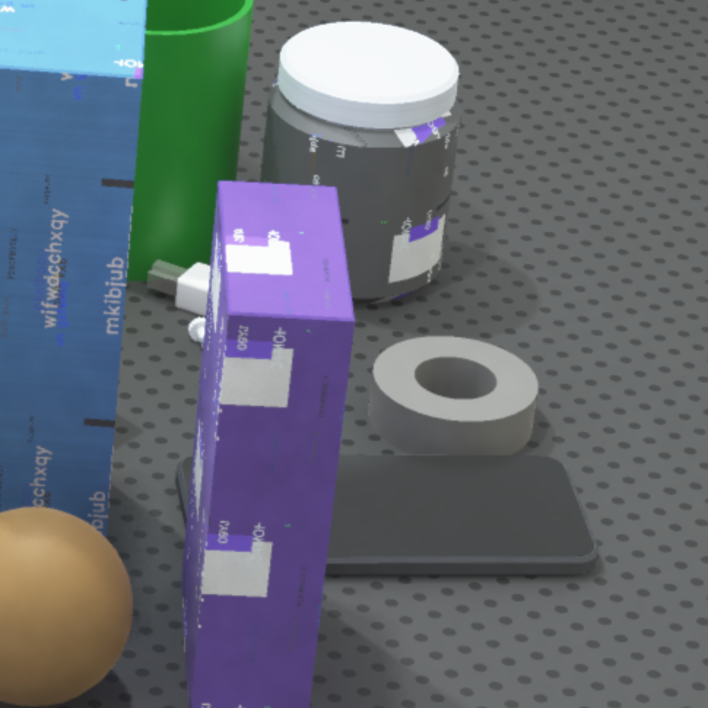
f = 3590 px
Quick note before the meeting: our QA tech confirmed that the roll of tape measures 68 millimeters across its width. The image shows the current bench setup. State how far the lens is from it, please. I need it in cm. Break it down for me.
Actual size ≈ 6.8 cm (from the question)
Endpoints: (370, 395), (536, 395)
Size in the image = 536 − 370 = 166 px
Depth = focal length × actual size / size in the image = 3590 × 6.8 / 166 = 147.1 cm
